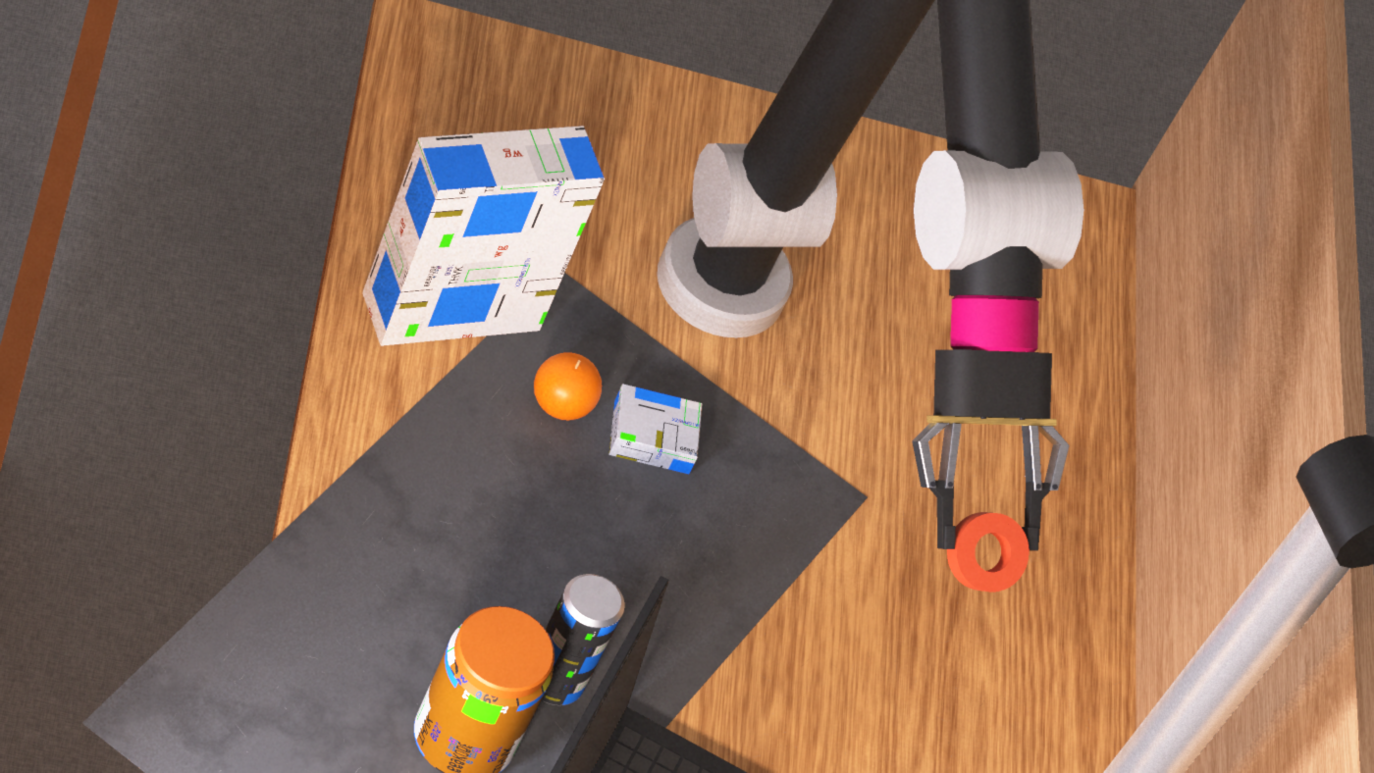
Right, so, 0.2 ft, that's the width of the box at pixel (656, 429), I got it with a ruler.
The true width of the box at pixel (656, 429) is 0.2 ft.
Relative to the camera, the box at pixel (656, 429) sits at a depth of 8 ft.
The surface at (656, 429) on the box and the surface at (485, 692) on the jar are 1.1 ft apart.
